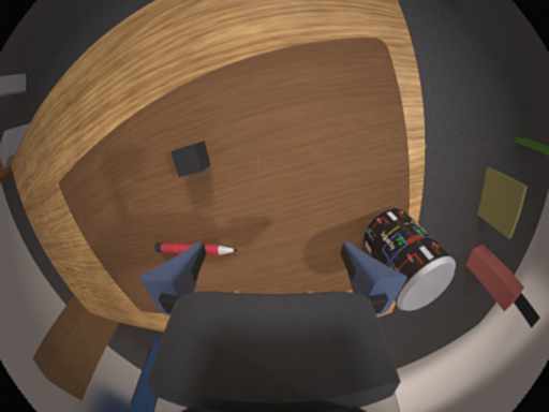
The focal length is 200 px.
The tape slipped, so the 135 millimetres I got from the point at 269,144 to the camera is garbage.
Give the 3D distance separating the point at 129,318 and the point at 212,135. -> The distance is about 543 millimetres.
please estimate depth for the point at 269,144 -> The point at 269,144 sits about 192 millimetres away.
